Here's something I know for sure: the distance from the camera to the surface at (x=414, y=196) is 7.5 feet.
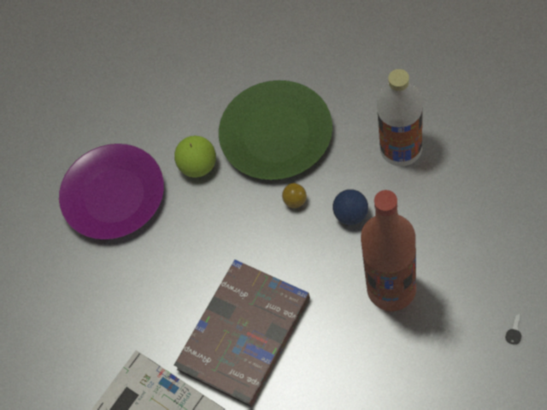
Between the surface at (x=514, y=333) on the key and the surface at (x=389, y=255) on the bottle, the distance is 1.2 feet.
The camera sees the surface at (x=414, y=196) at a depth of 7.5 feet.
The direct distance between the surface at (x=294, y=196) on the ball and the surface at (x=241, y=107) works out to 0.9 feet.
